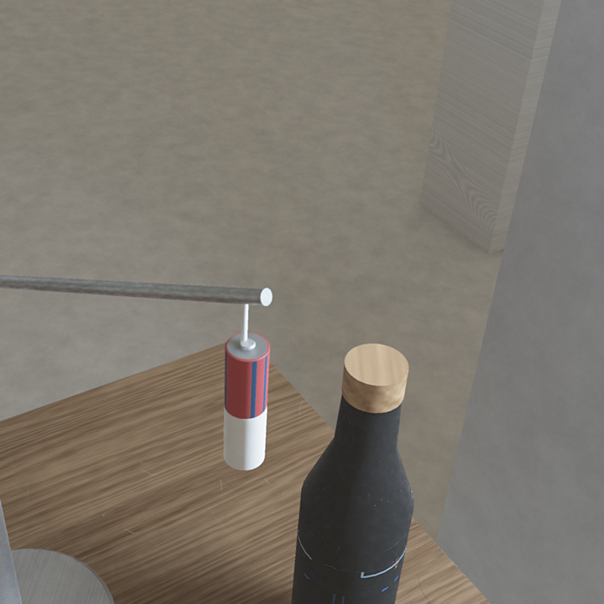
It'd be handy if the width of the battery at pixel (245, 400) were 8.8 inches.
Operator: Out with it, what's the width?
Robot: 0.5 inches.
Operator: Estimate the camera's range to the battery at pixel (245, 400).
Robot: 11.5 inches.
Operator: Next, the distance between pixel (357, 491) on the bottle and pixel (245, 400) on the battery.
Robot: 6.7 inches.
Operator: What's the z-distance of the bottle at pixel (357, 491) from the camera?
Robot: 17.5 inches.
